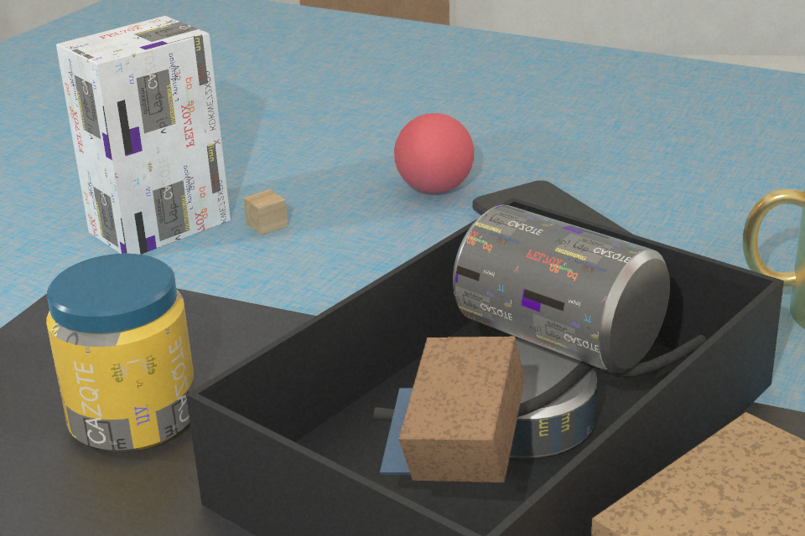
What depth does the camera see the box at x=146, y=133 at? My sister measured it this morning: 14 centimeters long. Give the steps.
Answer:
Actual size = 14.0 cm (given)
Opposite edges: (130, 25), (168, 244)
Size in the image = √((168 - 130)² + (244 - 25)²) = 222 px
Focal length ≈ 1280 px
Depth = focal length × actual size / size in the image = 1280 × 14.0 / 222 = 80.7 cm
